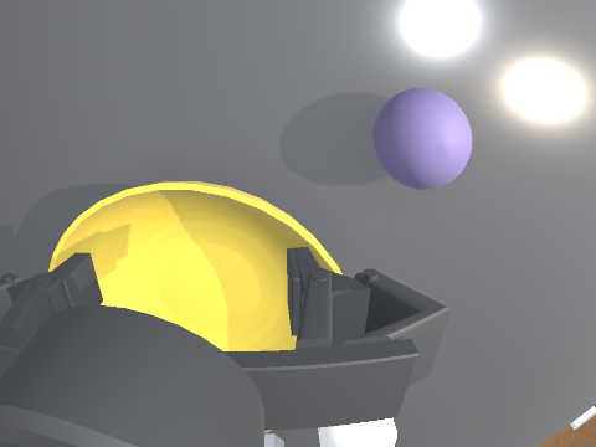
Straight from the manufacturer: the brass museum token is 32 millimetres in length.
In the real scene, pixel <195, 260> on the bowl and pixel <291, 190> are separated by 79 millimetres, point to point.
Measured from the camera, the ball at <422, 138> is 151 millimetres away.
